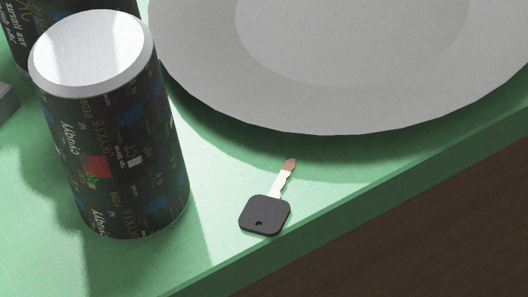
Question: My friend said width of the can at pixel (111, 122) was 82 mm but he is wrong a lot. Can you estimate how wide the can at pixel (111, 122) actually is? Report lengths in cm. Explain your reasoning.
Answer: Depth ~ 64.3 cm
Edges: (55, 144), (170, 105)
Size in pixels = sqrt((170 - 55)**2 + (144 - 105)**2) = 121 px
Focal length ~ 1210 px
True size = depth * size in pixels / focal length = 64.3 * 121 / 1210 = 6.4 cm
